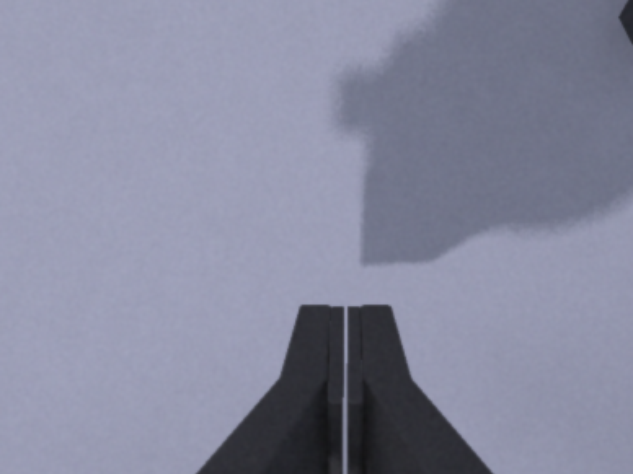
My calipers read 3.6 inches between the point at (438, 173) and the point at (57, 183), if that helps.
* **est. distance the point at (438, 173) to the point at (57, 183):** 3.6 inches.
